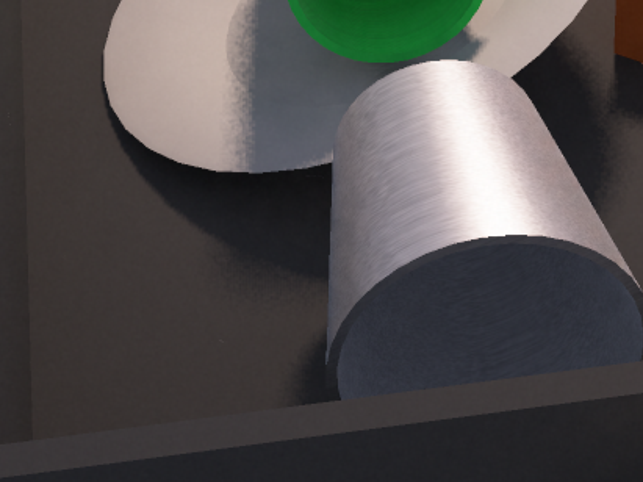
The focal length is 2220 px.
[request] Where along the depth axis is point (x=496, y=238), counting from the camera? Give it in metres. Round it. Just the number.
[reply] 0.56
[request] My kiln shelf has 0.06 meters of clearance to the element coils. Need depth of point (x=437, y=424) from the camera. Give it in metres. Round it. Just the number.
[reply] 0.54
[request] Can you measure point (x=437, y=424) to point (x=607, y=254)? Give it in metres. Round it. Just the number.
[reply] 0.07
